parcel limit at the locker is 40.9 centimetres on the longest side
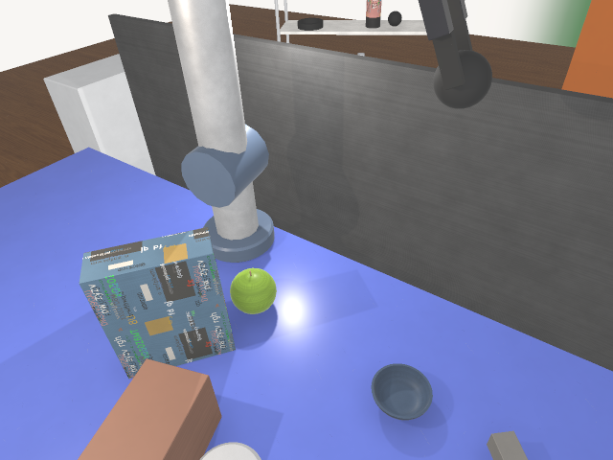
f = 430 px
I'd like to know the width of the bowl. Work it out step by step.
Depth: about 58.6 cm
Edges: (372, 391), (432, 391)
Span in pixels = 432 - 372 = 60 px
Real span = depth * span in pixels / focal length = 58.6 * 60 / 430 = 8.2 cm
